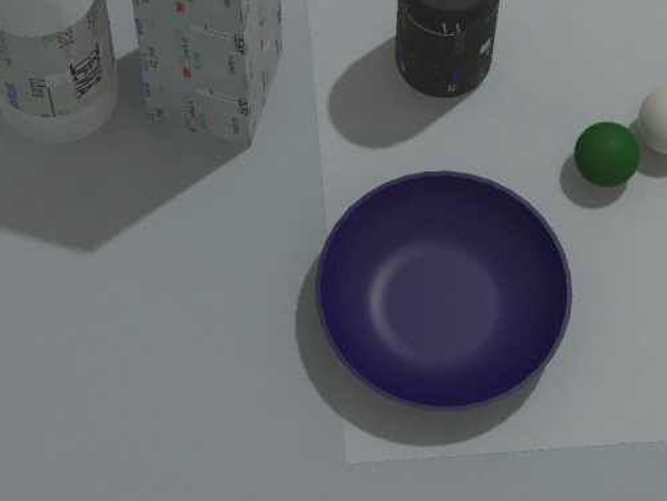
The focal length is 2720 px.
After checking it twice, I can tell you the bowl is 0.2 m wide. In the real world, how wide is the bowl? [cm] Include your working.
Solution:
Real span = 20.0 cm, as given
No estimate is needed, so the answer is 20.0 cm.
